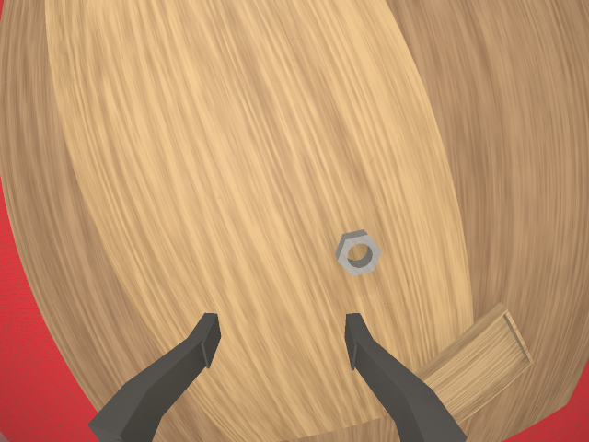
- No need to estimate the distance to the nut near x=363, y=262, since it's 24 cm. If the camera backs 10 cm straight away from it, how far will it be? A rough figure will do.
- 34 cm.
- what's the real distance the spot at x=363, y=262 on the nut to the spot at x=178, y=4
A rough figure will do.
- Around 29 cm.
